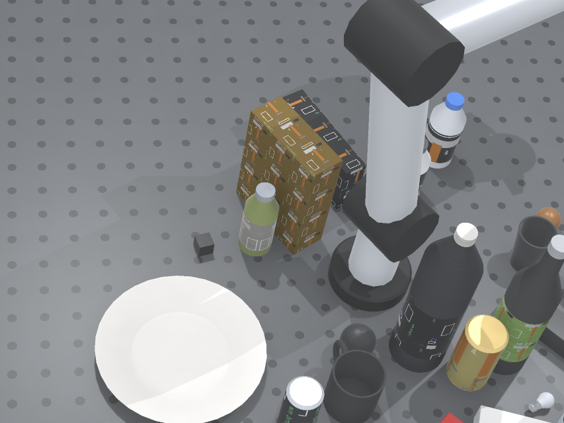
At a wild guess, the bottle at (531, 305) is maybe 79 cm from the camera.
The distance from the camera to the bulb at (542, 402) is 191 cm.
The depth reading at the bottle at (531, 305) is 181 cm.
